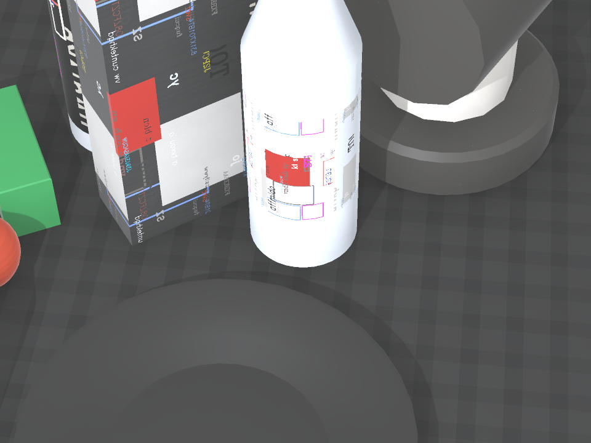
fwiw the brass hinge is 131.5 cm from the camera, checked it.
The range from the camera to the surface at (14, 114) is 84.7 cm.
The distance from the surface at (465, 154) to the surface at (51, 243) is 23.5 cm.
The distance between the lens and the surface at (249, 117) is 75.6 cm.
